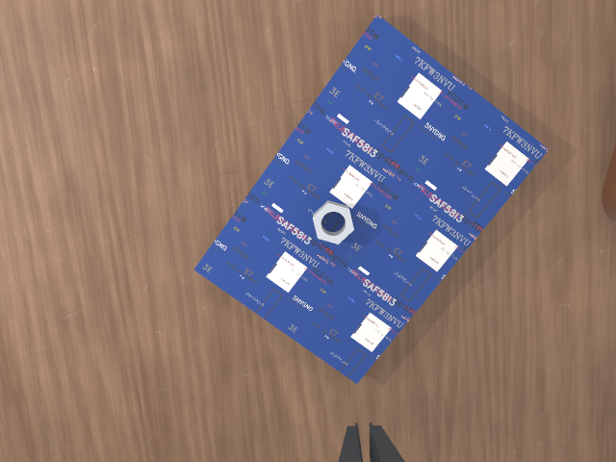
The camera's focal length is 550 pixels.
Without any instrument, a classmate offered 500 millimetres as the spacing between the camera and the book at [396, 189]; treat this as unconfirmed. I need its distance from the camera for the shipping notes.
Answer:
380 millimetres
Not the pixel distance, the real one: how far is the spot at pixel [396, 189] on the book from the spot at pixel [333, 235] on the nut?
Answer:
54 millimetres
